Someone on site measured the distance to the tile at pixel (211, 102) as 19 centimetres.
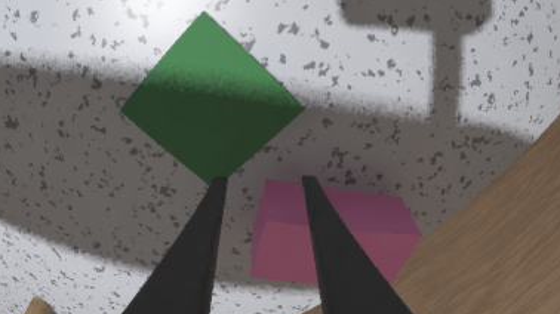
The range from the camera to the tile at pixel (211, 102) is 19 centimetres.
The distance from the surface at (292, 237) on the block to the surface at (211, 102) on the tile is 9 centimetres.
